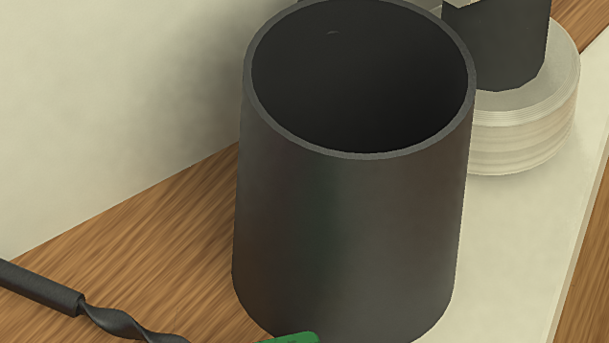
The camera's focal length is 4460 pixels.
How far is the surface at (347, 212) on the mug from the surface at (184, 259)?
approx. 0.11 meters
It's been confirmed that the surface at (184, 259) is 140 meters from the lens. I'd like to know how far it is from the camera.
Roughly 1.67 meters. The 140 meters figure must have the wrong number or unit.
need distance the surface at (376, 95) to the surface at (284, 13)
approx. 0.06 meters
